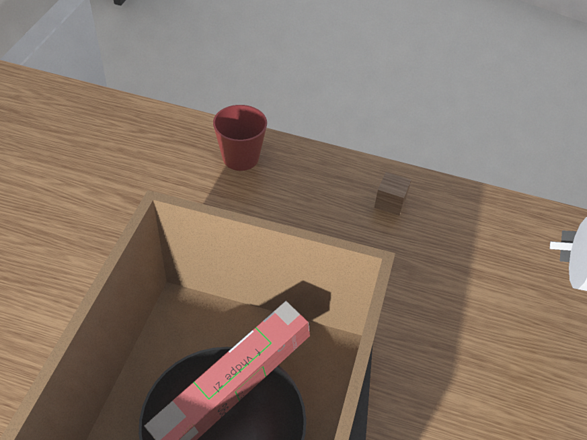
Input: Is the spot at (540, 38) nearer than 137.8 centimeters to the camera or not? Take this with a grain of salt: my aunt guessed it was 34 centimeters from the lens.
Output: No.
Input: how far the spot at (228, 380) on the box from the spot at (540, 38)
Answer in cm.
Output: 239.7
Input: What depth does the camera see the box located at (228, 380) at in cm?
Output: 75.3
